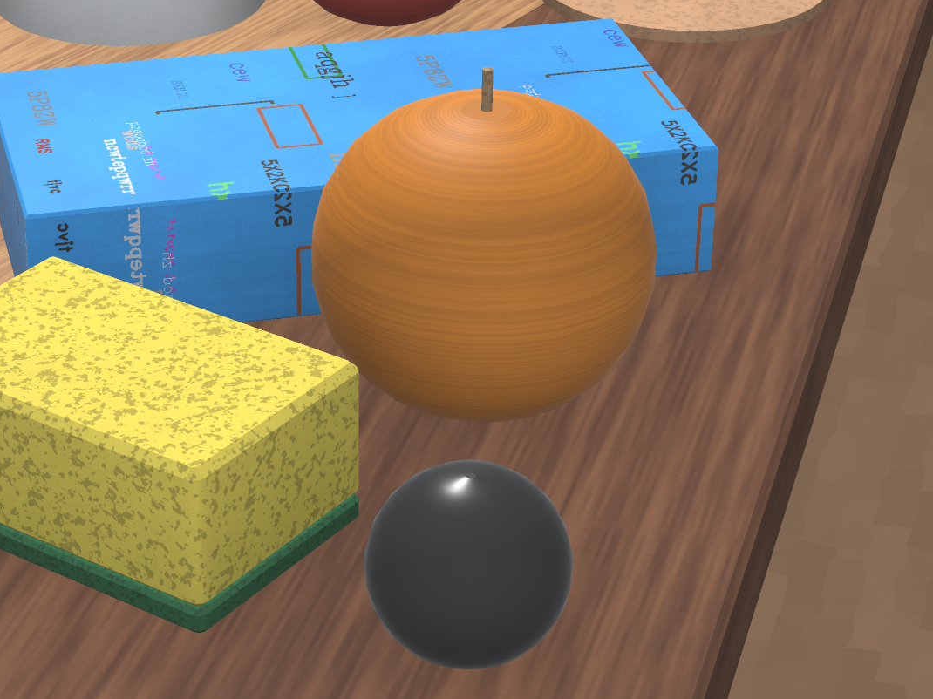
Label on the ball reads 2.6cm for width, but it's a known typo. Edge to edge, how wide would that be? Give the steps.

Depth ≈ 56.6 cm
Edges: (364, 564), (572, 564)
Size in the image = 572 - 364 = 208 px
Focal length ≈ 2800 px
Actual size = depth × size in the image / focal length = 56.6 × 208 / 2800 = 4.2 cm
